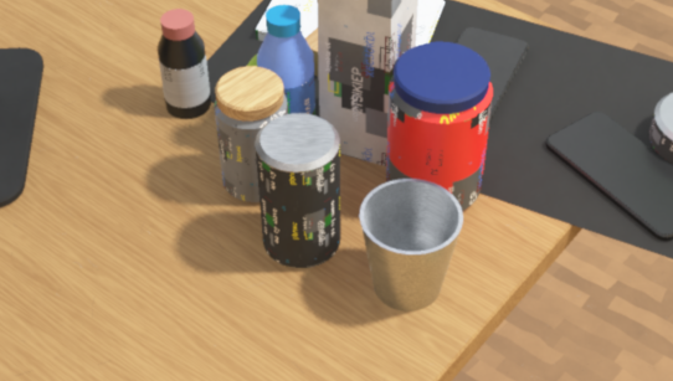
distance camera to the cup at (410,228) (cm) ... 90.8
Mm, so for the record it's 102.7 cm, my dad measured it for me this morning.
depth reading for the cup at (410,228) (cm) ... 102.7
